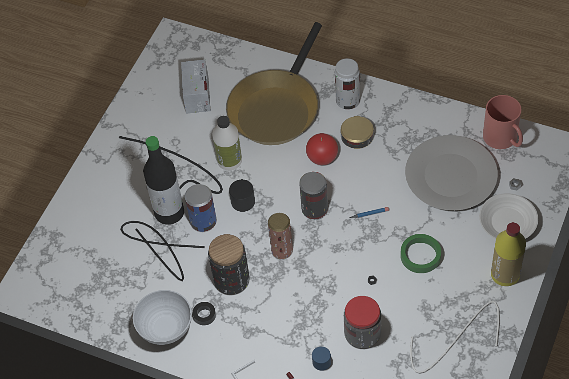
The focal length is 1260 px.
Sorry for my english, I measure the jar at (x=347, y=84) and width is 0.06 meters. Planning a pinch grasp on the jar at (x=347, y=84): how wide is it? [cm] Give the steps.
True span = 6.0 cm (your figure)
Answer: 6.0 cm
